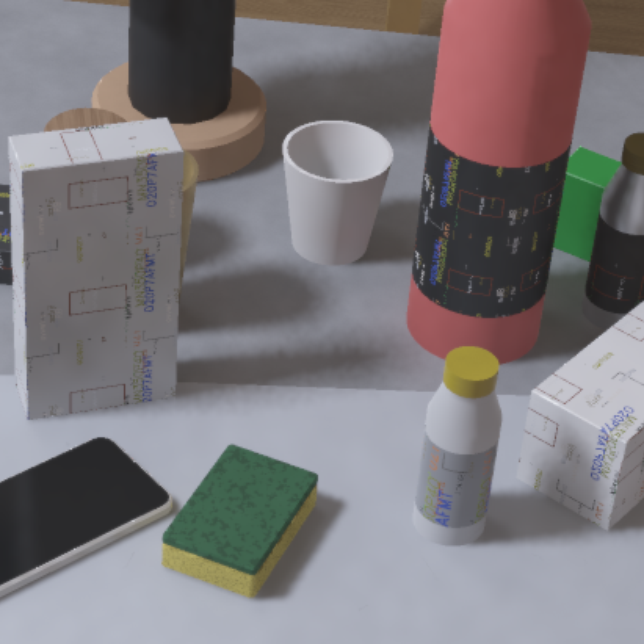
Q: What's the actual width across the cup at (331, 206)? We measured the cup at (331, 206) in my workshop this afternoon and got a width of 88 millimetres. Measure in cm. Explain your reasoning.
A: True size ≈ 8.8 cm (your figure)
So the width is 8.8 cm.
